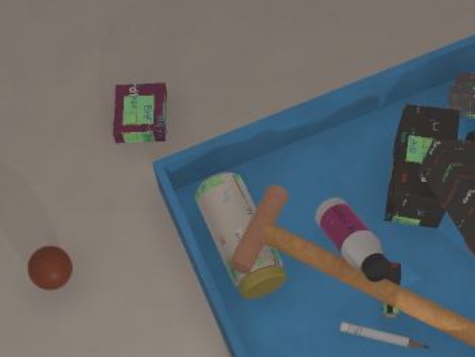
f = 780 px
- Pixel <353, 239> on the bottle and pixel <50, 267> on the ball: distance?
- 36 cm
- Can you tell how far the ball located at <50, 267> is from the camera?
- 96 cm
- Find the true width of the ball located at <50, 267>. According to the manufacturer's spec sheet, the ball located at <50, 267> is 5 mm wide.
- I think there's been a mix-up: it looks like 5 cm, not 5 mm.
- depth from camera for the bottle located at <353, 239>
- 87 cm
